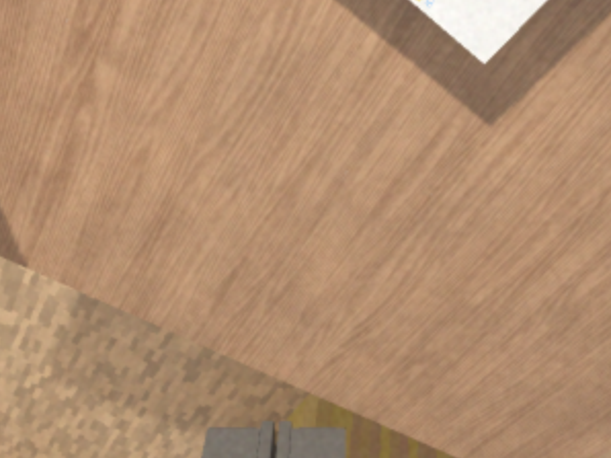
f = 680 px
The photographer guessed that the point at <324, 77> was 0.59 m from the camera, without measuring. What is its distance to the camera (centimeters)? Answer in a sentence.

The point at <324, 77> sits about 39.4 centimetres away.

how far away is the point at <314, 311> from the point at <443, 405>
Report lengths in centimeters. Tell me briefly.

About 14.5 centimetres.

